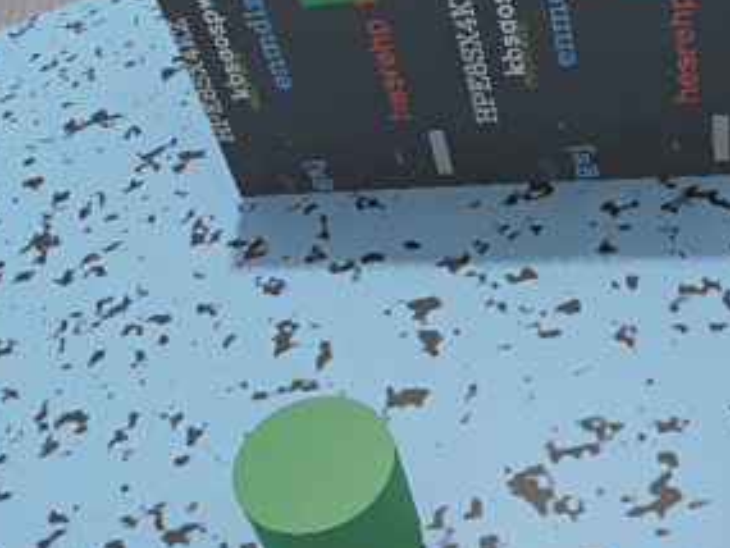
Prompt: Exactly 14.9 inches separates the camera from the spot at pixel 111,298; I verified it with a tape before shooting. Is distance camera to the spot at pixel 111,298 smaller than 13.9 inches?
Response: No

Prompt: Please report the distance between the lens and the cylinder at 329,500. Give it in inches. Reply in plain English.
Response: The z-distance from the camera to the cylinder at 329,500 is 9.7 inches.

